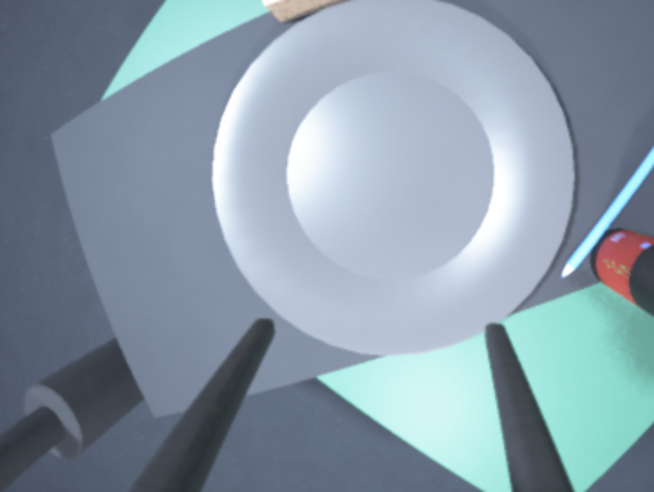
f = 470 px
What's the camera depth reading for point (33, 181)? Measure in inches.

Its depth is about 51.4 in.

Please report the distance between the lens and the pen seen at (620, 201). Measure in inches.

11.7 in, roughly.

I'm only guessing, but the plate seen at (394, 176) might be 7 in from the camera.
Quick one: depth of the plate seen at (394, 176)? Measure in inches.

Somewhere near 13.2 in.

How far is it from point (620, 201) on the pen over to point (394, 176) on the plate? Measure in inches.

Just about 6.7 in.

